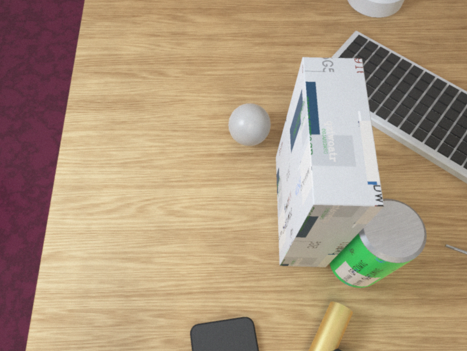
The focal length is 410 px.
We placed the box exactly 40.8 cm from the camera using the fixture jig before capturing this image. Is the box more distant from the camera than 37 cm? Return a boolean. True
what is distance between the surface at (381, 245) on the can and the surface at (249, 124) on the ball 26.7 cm
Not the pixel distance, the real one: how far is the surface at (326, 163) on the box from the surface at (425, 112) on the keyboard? 38 cm
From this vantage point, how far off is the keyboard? 68.5 cm
